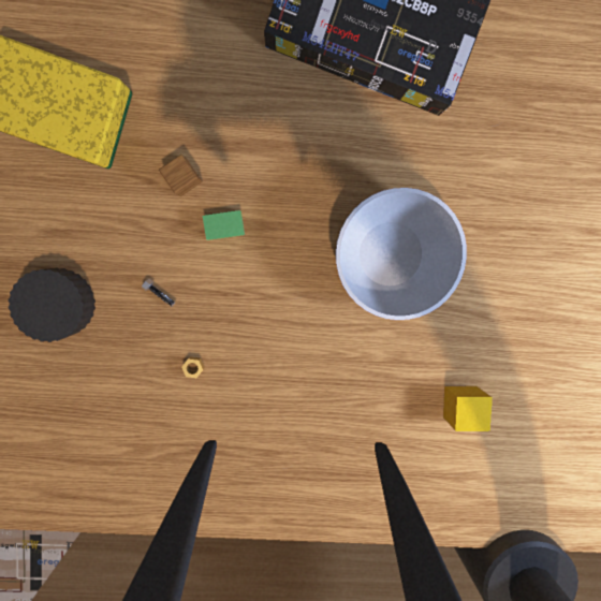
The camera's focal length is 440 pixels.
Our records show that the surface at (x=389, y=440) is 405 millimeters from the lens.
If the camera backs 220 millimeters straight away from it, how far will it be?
625 millimeters.
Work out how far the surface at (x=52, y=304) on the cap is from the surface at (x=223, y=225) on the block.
152 millimeters.
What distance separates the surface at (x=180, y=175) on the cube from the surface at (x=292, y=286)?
128 millimeters.
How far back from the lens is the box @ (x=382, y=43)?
336 millimeters.
